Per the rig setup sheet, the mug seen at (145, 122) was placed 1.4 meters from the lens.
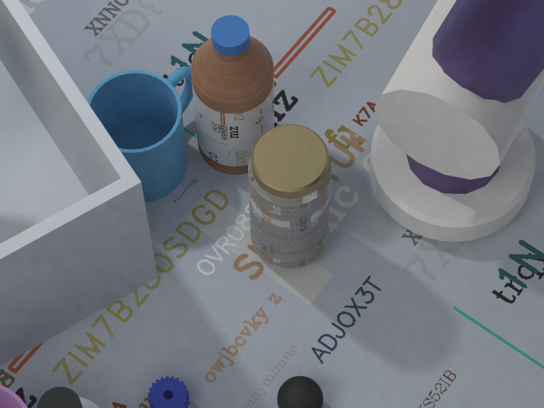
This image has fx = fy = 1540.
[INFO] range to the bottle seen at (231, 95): 1.27 meters
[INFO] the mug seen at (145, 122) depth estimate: 1.4 meters
